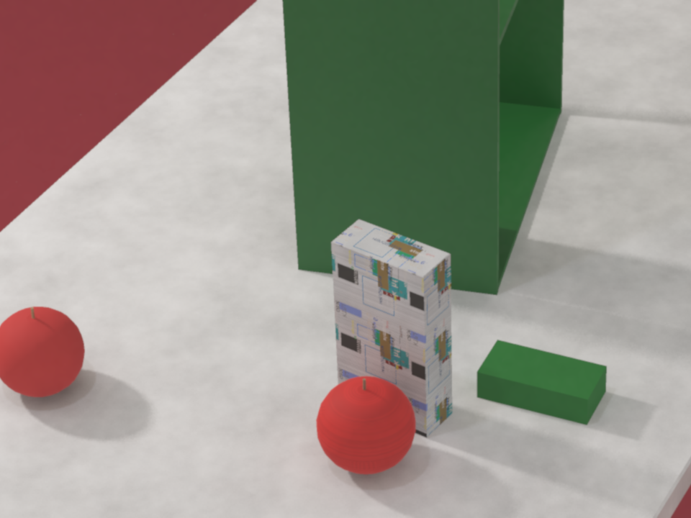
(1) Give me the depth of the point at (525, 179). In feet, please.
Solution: 7.1
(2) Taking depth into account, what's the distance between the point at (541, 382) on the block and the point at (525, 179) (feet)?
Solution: 1.1
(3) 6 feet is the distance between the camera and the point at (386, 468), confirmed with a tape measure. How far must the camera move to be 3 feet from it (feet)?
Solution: 3
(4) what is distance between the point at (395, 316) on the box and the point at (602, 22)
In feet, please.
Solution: 2.3
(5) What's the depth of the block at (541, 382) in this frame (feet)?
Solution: 6.2
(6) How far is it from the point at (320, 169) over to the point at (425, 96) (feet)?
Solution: 0.4
